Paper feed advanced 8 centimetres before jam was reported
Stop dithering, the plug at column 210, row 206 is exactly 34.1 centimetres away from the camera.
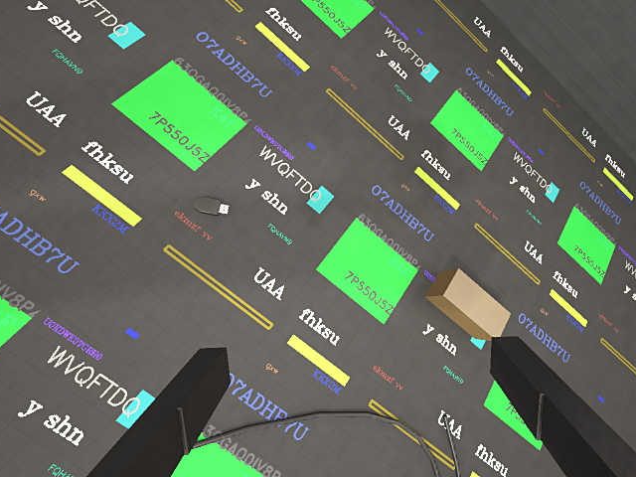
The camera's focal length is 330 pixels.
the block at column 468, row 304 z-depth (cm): 34.7
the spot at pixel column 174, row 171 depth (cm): 34.6
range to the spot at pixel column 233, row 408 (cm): 31.5
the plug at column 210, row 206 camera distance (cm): 34.1
